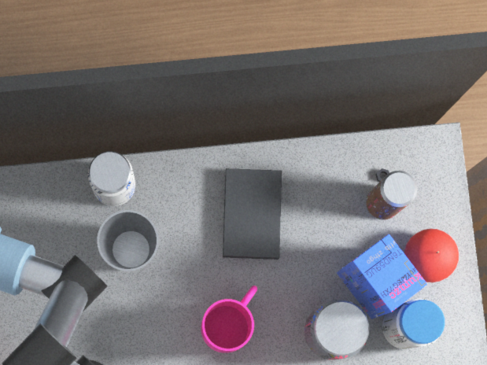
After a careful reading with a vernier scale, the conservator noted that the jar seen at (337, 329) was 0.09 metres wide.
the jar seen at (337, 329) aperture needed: 0.09 metres
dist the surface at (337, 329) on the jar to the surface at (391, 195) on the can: 0.2 metres
